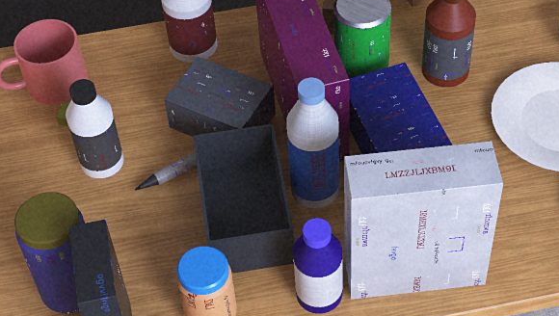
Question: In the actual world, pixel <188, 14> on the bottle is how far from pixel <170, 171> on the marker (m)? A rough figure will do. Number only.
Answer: 0.2

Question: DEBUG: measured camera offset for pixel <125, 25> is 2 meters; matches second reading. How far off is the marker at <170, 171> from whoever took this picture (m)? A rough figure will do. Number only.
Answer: 1.4

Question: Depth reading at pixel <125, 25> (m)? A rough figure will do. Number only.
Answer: 2

